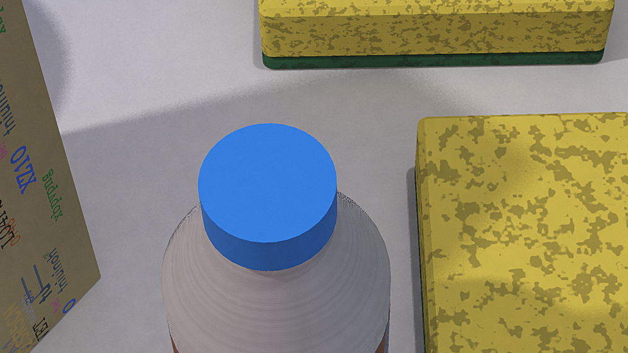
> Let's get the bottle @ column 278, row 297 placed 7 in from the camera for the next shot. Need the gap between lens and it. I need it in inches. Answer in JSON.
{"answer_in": 14}
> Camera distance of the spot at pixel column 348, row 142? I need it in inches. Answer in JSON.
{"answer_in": 21}
